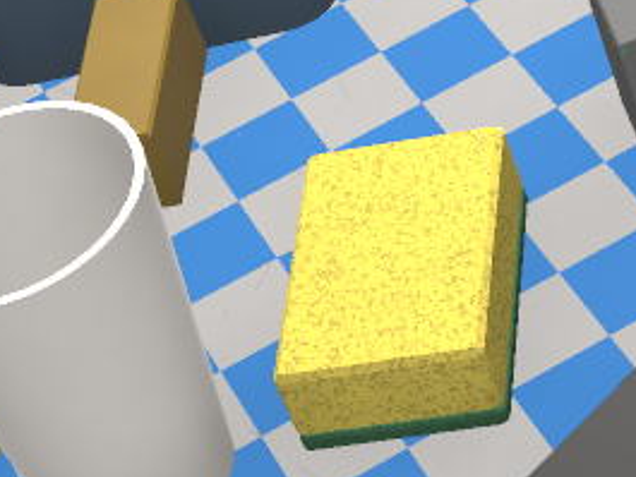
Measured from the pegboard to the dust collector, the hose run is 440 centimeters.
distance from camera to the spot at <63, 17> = 106.5 centimeters
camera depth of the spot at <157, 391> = 87.3 centimeters
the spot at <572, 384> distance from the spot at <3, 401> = 16.5 centimeters
